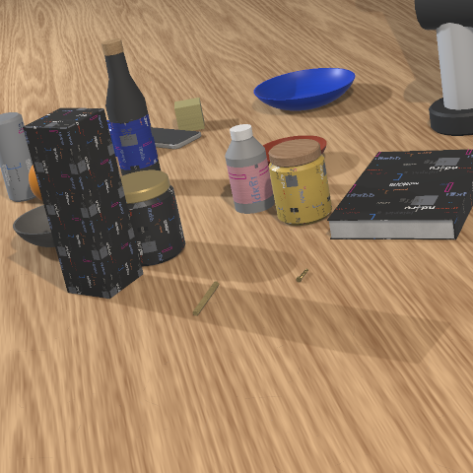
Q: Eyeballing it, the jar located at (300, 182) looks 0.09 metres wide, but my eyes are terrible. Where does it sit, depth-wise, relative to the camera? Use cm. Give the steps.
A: Real size ≈ 7.2 cm
Endpoints: (272, 187), (326, 178)
Apparent size = √((326 - 272)² + (187 - 178)²) = 55 px
Focal length ≈ 1060 px
Distance from the camera = focal length × real size / apparent size = 1060 × 7.2 / 55 = 138.8 cm
